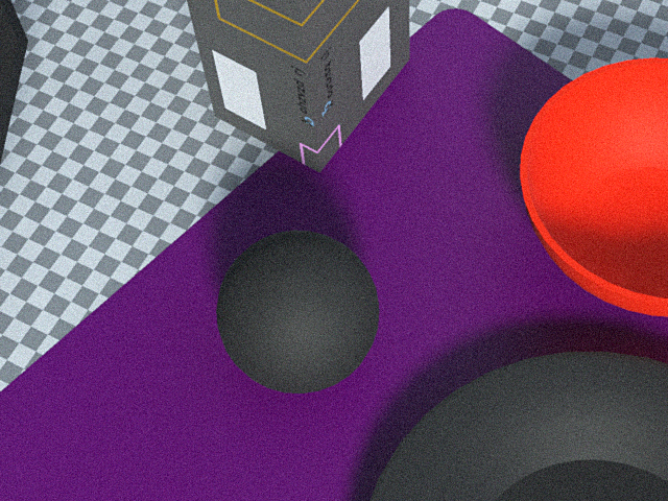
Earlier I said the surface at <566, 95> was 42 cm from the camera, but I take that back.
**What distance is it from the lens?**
52.4 cm.

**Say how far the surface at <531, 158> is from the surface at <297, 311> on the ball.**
12.9 cm.

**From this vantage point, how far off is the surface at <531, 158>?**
51.6 cm.

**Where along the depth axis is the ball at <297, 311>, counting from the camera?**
46.2 cm.

